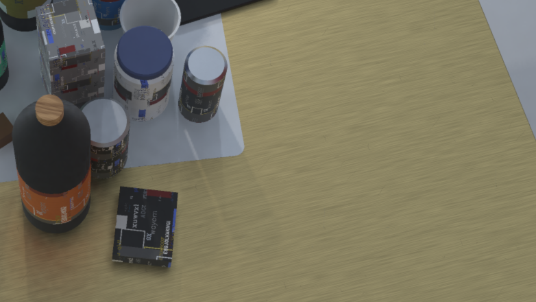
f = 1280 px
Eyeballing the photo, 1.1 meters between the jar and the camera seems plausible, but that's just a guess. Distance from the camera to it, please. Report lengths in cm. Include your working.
True size ≈ 7.2 cm
Edge pixels: (114, 69), (171, 77)
Size in pixels = √((171 − 114)² + (77 − 69)²) = 58 px
Depth = focal length × true size ÷ size in pixels = 1280 × 7.2 ÷ 58 = 158.9 cm
